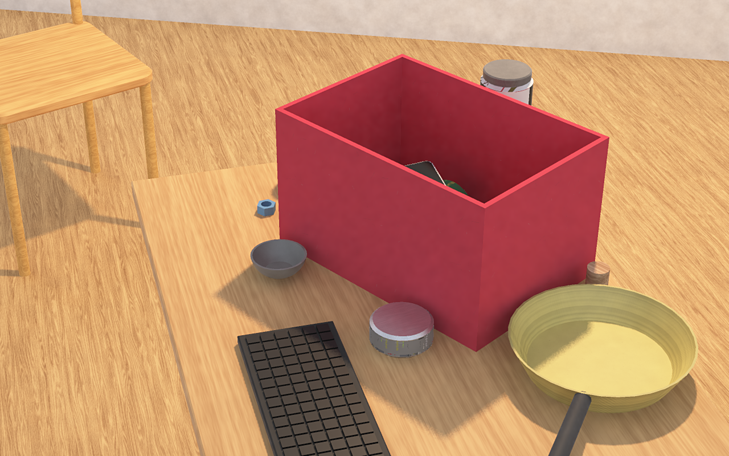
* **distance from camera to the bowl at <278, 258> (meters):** 1.9
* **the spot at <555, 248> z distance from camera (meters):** 1.77
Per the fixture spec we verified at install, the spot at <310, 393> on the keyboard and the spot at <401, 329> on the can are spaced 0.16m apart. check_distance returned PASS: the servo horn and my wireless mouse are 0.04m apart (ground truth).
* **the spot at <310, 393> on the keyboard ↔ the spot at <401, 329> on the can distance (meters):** 0.16
